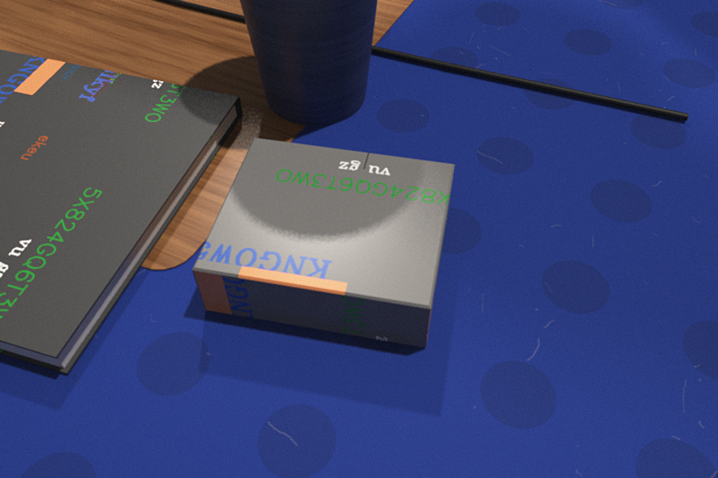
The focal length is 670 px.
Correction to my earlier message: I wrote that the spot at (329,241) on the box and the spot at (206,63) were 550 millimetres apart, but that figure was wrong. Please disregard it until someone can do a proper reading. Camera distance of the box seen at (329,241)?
~243 millimetres
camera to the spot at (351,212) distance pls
~252 millimetres
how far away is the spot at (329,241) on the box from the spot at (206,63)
~166 millimetres
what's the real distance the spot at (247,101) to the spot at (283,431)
~178 millimetres
